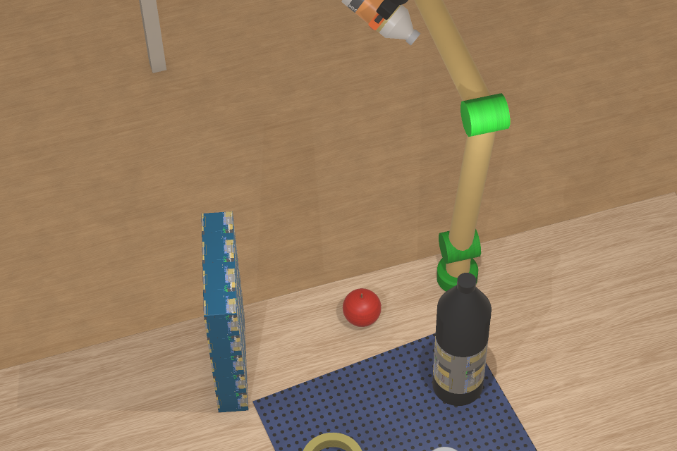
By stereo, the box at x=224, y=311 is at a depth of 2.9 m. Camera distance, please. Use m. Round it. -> You said it's 2.9 m.
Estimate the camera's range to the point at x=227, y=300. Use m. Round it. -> It's 2.9 m away.
